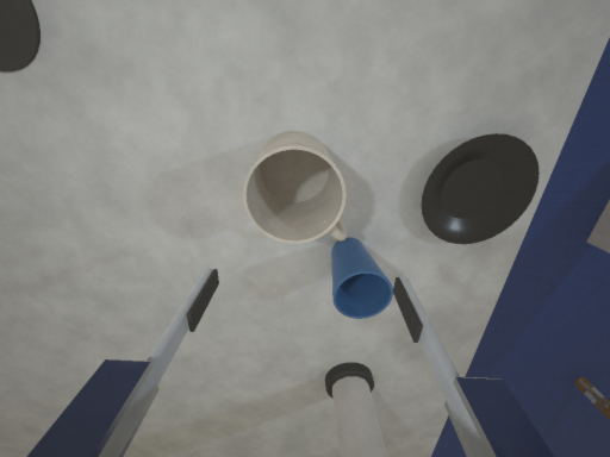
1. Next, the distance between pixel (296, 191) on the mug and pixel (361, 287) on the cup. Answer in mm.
~151 mm.
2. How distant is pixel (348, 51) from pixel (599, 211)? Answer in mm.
~1651 mm.
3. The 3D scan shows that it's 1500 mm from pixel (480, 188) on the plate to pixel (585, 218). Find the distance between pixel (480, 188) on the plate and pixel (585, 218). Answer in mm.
1500 mm.
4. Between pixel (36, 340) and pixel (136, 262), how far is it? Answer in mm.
~262 mm.
